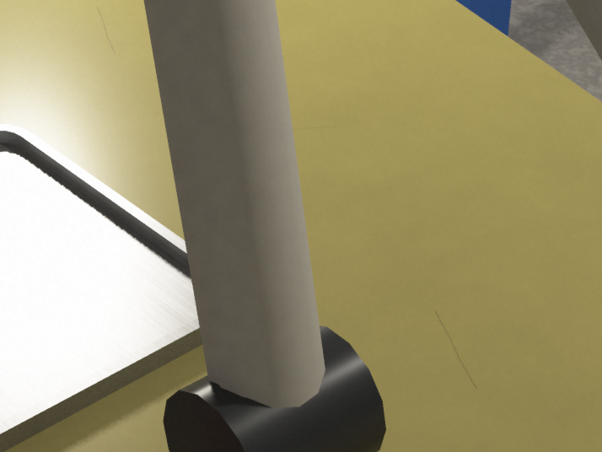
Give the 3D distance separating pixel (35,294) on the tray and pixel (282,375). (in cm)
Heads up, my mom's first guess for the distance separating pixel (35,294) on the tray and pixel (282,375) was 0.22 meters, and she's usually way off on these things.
28.2 cm.
